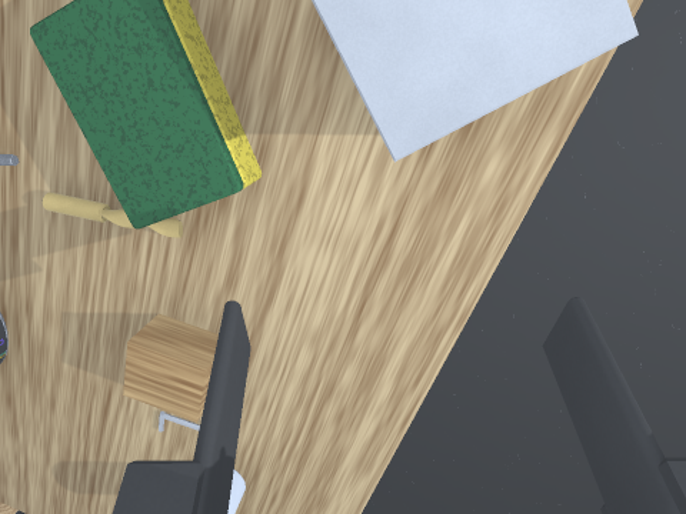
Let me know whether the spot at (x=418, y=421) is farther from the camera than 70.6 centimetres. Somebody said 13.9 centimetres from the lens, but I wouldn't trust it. yes
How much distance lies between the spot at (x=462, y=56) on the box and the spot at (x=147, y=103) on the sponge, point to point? approx. 13.6 centimetres
